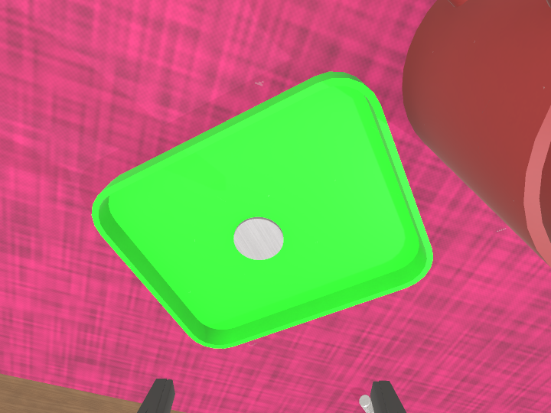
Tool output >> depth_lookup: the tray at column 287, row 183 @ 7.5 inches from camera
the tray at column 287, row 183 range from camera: 7.5 inches.
